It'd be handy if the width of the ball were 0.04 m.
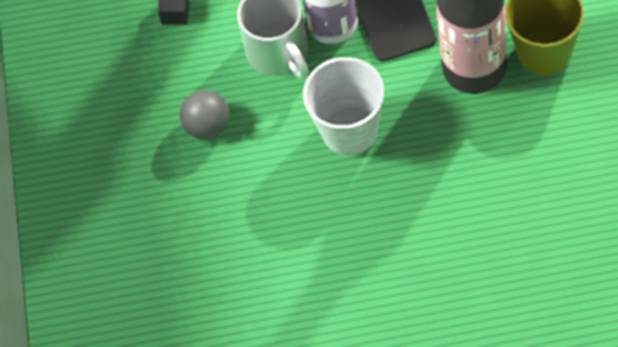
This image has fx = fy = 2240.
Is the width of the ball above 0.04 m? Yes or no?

yes

